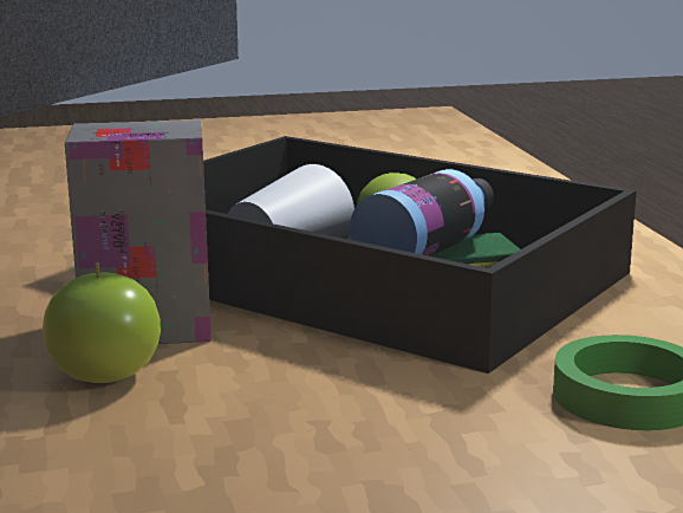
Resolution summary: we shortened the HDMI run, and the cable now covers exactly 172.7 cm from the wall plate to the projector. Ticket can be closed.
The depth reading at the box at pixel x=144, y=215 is 84.2 cm.
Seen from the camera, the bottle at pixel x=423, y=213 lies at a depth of 89.5 cm.
